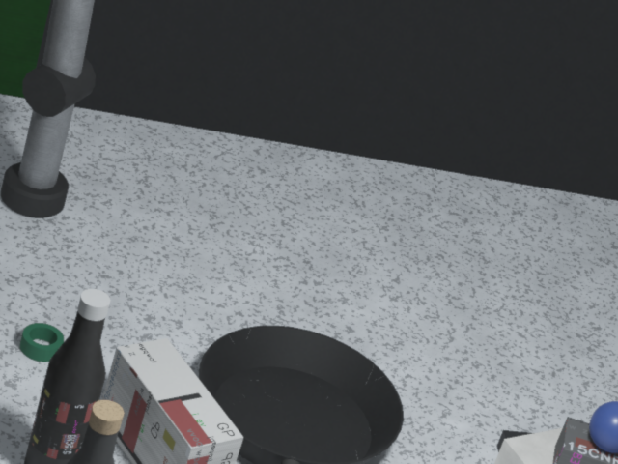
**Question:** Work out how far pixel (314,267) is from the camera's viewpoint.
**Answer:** about 2.69m

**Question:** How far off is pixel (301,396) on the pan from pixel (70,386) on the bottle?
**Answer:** about 0.39m

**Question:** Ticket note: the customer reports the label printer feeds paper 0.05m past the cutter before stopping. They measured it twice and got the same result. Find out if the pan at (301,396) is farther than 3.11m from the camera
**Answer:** no

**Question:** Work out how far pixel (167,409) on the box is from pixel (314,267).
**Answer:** about 0.51m

